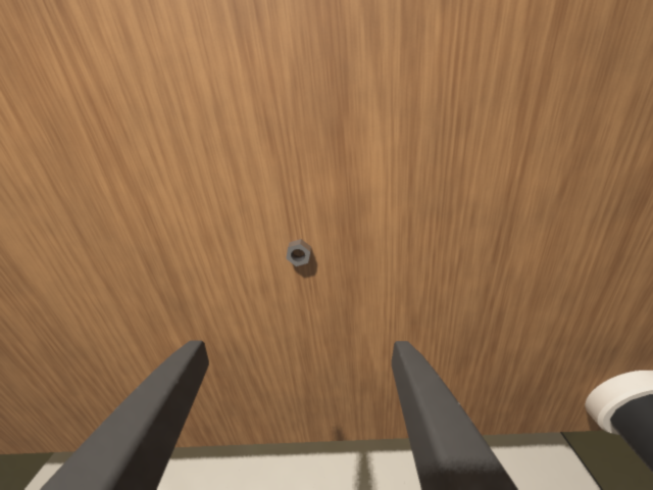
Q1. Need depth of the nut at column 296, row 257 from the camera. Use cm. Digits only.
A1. 23.8

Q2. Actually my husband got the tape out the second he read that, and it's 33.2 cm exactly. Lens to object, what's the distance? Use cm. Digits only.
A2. 33.2

